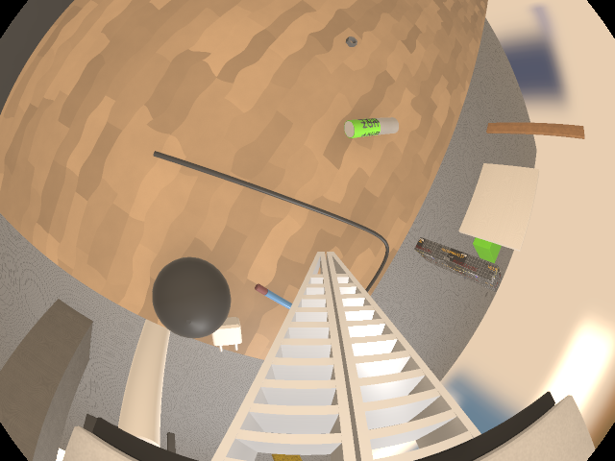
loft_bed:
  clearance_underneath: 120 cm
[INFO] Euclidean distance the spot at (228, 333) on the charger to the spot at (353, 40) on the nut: 38 cm
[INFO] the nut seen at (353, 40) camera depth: 21 cm
